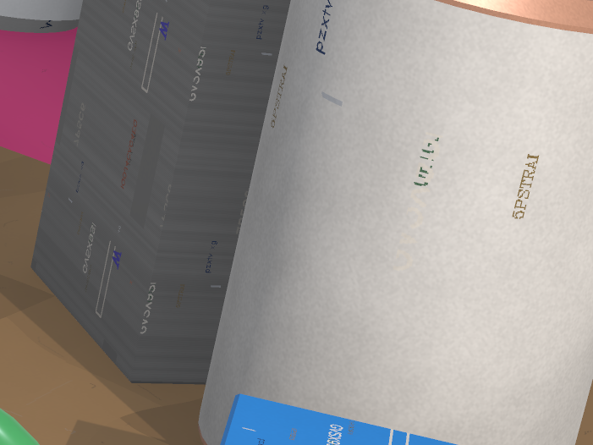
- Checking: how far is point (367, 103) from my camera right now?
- 443 millimeters.
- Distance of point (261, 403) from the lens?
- 444 millimeters.
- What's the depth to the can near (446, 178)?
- 441 millimeters.
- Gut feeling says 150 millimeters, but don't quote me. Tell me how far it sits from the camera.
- 441 millimeters.
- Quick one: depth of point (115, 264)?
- 526 millimeters.
